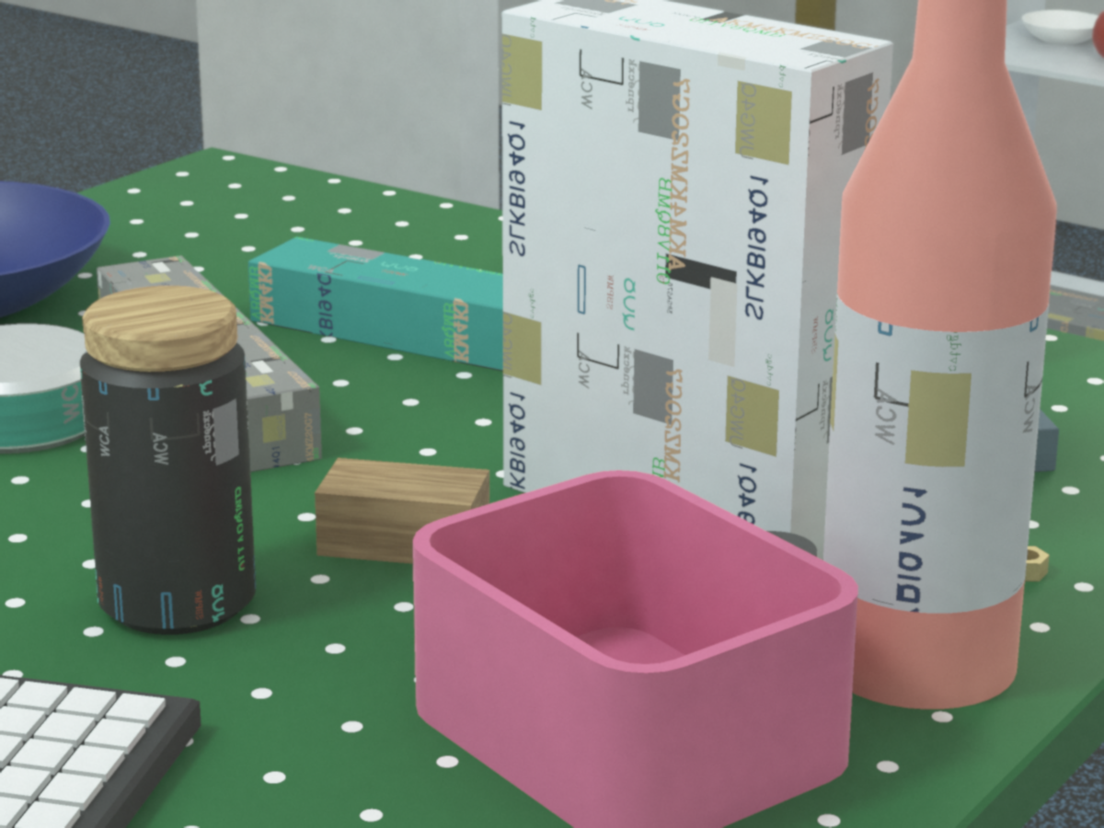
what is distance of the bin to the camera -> around 957 millimetres
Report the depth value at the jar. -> around 927 millimetres
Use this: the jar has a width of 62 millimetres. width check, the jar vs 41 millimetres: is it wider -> yes
